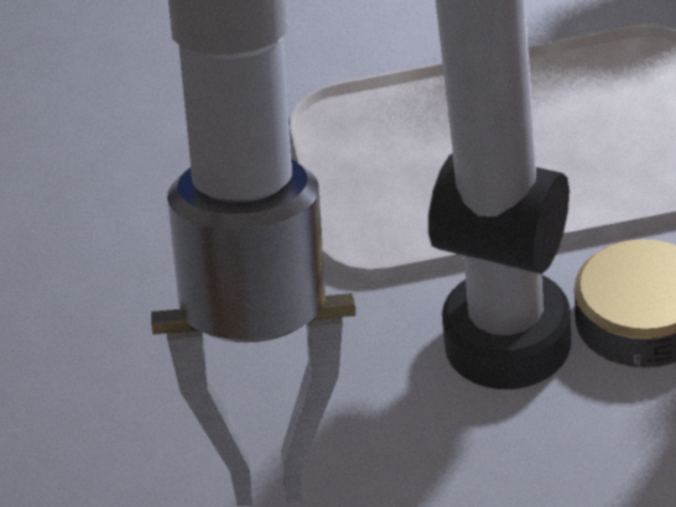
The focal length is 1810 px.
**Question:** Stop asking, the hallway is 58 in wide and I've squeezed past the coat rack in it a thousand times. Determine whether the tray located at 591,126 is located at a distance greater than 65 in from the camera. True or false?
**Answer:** false

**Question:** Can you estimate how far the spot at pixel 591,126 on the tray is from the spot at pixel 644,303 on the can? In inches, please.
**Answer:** 8.3

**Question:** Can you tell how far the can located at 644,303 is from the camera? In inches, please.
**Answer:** 43.2

